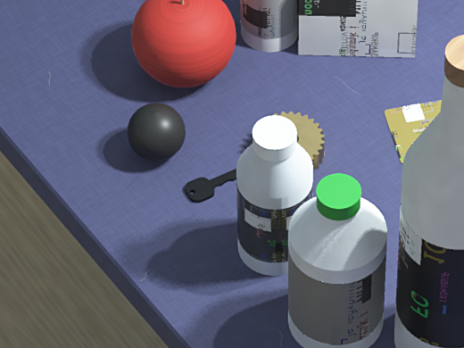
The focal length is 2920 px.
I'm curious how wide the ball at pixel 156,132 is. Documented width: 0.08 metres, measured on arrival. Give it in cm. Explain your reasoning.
Actual size = 8.0 cm, as given
Answer: 8.0 cm
